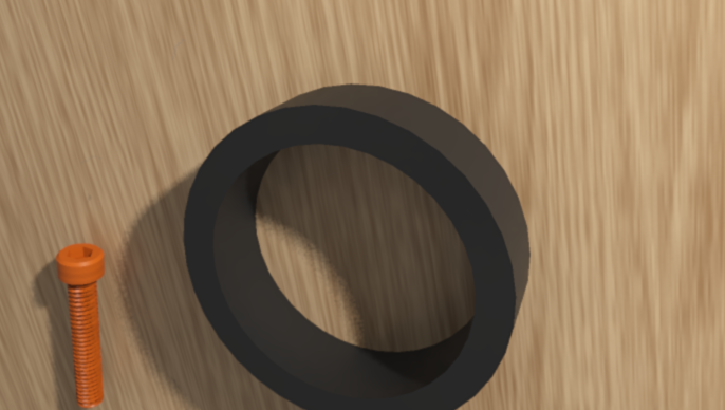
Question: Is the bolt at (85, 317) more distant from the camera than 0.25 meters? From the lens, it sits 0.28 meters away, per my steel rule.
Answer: Yes

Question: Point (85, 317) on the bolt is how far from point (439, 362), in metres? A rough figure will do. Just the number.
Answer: 0.15

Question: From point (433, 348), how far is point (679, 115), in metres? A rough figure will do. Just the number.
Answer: 0.11

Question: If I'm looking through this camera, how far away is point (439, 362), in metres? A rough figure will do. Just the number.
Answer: 0.22

